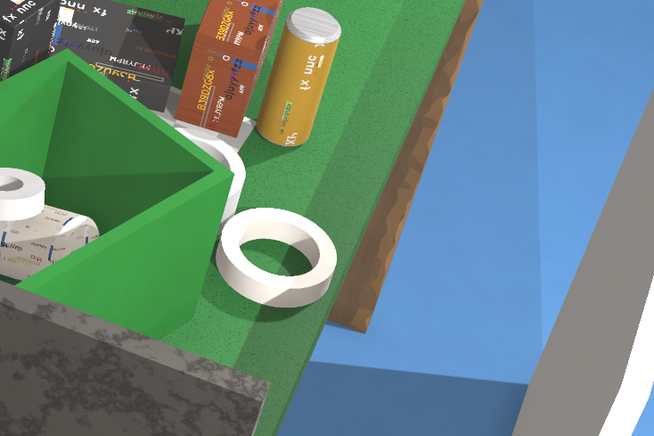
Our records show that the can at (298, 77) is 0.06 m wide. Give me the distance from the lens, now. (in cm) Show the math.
True size = 6.0 cm (as stated)
Opposite edges: (272, 69), (324, 85)
Size in pixels = √((324 - 272)² + (85 - 69)²) = 54 px
Focal length ≈ 2620 px
Distance = focal length · true size / size in pixels = 2620 · 6.0 / 54 = 291.1 cm
